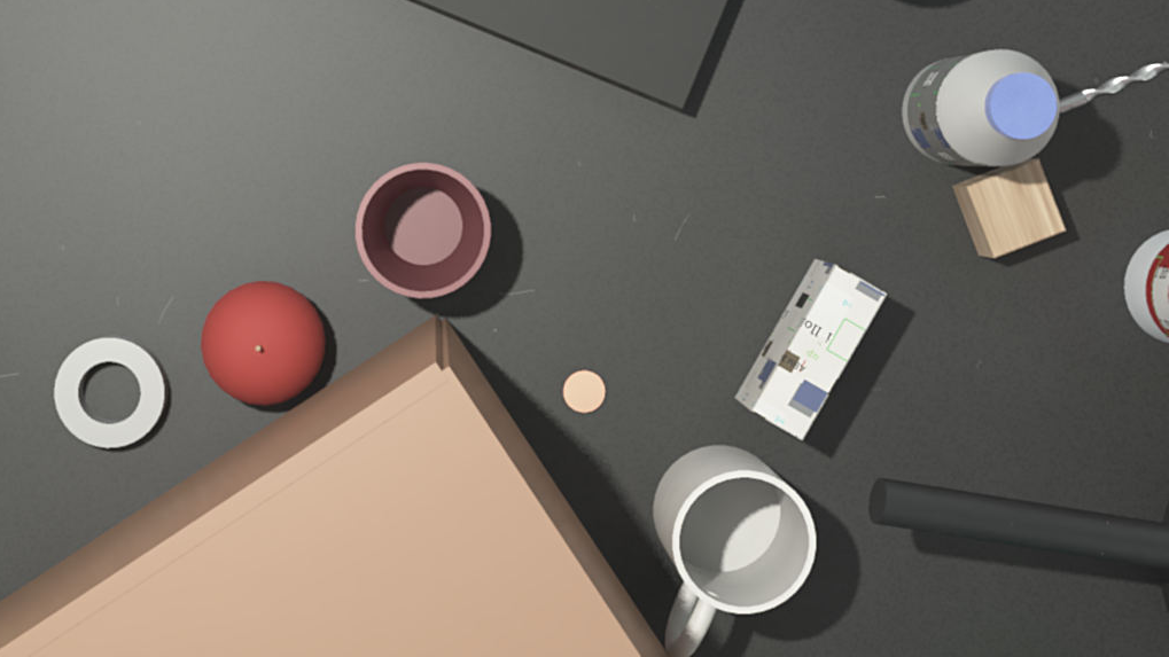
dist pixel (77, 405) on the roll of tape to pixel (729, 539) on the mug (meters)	0.34
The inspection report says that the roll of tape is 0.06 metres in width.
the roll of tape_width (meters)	0.06
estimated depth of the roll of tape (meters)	1.42
